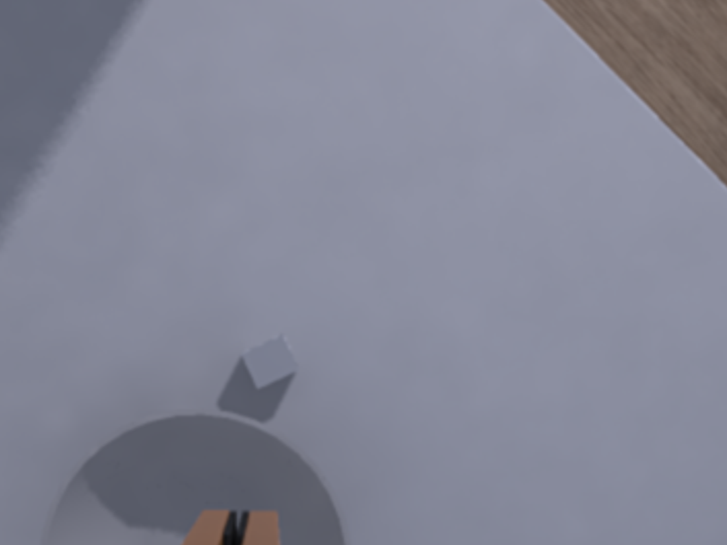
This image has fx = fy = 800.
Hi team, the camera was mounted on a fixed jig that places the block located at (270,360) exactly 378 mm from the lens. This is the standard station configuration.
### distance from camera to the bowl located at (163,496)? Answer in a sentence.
The depth is 382 mm.

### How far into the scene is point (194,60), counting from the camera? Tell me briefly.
Depth: 395 mm.

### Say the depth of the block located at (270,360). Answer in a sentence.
The depth is 378 mm.

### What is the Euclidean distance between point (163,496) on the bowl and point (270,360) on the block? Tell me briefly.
87 mm

